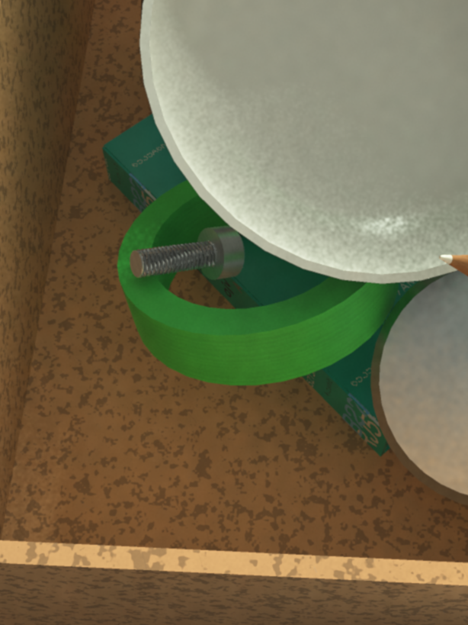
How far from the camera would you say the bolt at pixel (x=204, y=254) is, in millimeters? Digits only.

340

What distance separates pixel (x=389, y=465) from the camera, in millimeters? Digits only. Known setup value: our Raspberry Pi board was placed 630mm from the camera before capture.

368

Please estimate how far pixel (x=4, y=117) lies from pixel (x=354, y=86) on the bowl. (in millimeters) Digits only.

125

